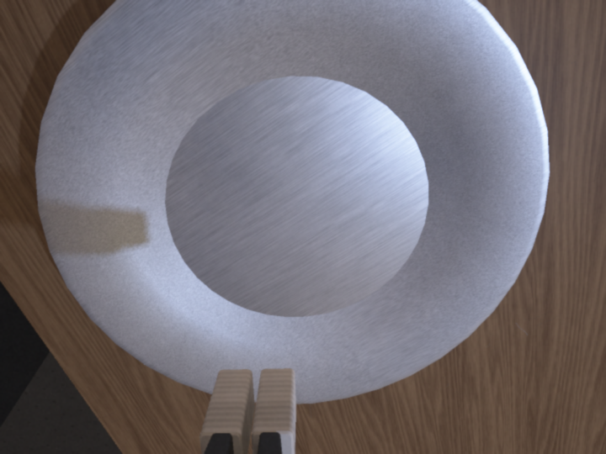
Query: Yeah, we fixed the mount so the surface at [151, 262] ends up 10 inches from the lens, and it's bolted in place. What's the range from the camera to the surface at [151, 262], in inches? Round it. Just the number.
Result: 10
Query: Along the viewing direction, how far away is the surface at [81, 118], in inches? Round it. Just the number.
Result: 8
